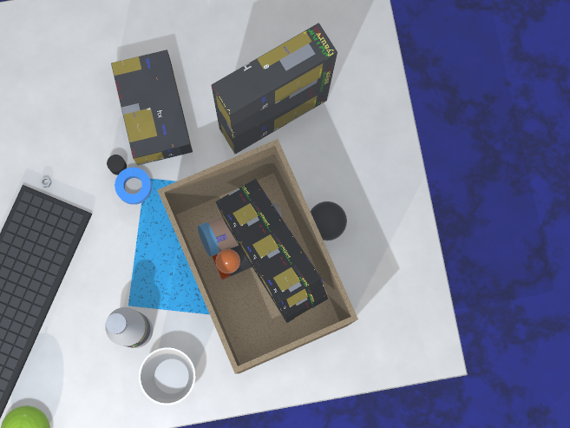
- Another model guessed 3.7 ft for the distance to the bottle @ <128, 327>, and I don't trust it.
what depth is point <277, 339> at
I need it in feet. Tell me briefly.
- Looks like 5.7 ft.
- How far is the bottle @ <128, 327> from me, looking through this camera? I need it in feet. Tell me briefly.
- 5.1 ft, roughly.
